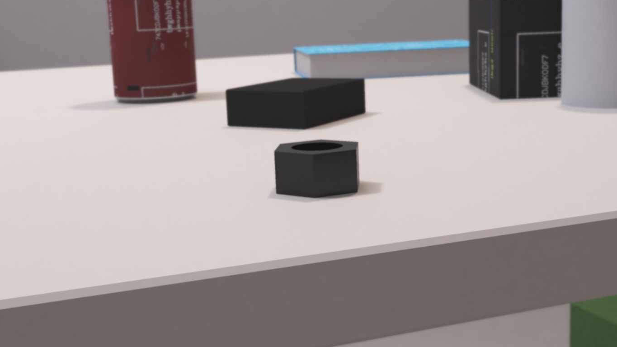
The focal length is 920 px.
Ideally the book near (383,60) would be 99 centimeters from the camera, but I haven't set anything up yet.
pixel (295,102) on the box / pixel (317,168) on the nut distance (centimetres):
19
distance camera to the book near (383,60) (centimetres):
84.9
